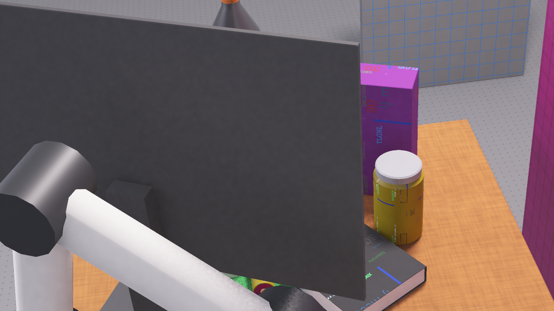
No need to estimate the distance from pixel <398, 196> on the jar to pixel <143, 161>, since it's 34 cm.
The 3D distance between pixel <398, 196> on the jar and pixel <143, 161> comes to 34 cm.
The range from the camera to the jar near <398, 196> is 112 cm.
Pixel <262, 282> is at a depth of 110 cm.
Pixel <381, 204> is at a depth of 114 cm.
